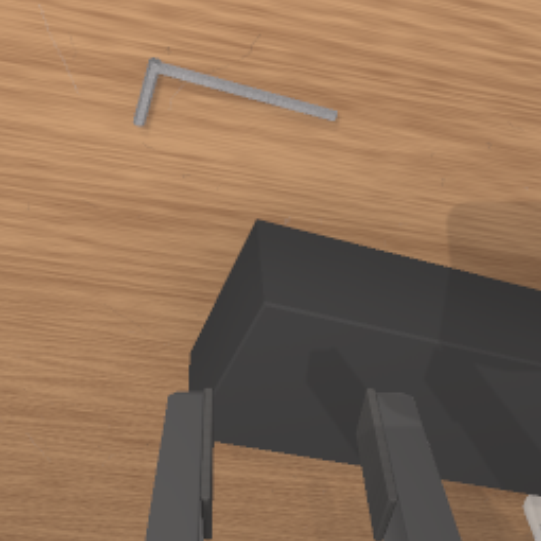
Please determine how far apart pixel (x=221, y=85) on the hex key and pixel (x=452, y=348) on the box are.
around 102 mm

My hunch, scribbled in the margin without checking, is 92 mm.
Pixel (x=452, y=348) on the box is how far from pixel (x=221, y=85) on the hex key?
around 102 mm

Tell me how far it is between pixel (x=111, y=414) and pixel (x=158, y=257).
around 97 mm

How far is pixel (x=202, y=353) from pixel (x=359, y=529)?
around 194 mm

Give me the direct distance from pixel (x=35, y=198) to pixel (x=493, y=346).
around 146 mm

